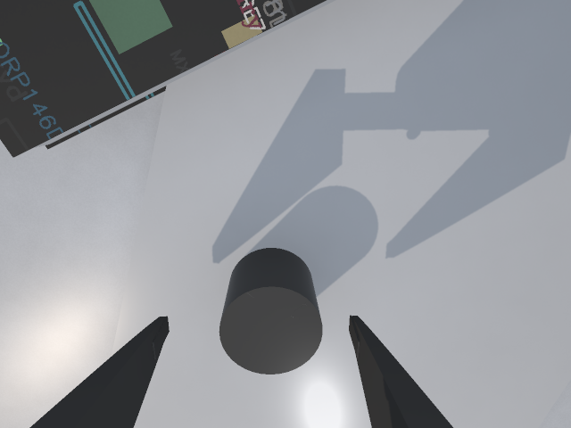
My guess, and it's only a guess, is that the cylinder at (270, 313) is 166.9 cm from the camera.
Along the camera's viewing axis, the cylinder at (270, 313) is 15 cm out.
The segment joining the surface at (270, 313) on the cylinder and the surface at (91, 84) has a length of 11.3 cm.
